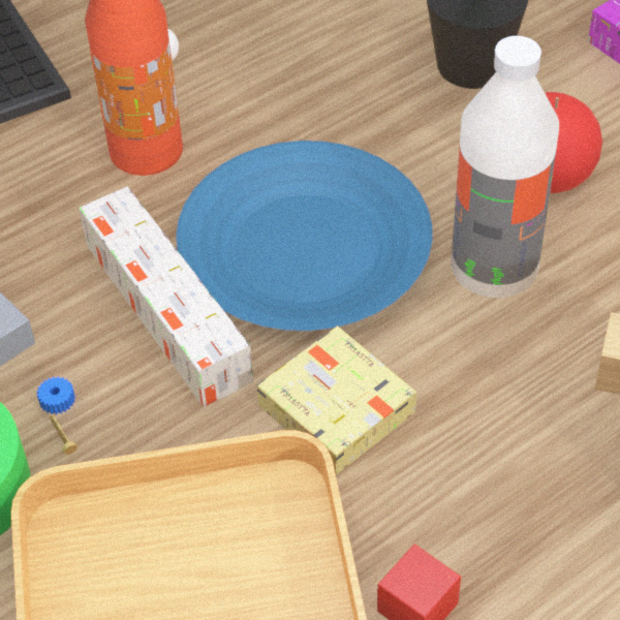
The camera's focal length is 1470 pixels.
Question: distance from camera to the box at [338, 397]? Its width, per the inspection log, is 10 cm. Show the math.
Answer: True size = 10.0 cm (given)
Edge pixels: (293, 359), (381, 438)
Size in the image = sqrt((381 - 293)**2 + (438 - 359)**2) = 118 px
Depth = focal length * true size / size in the image = 1470 * 10.0 / 118 = 124.6 cm
